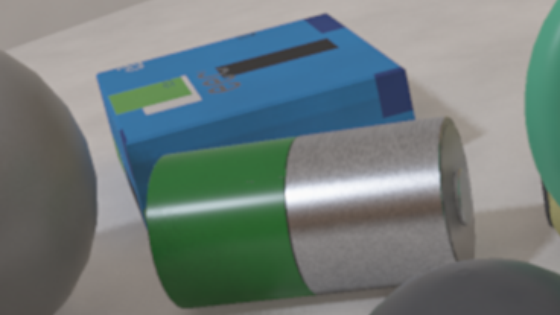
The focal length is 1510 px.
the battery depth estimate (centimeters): 29.4
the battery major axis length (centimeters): 6.5
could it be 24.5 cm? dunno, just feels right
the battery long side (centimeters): 6.5
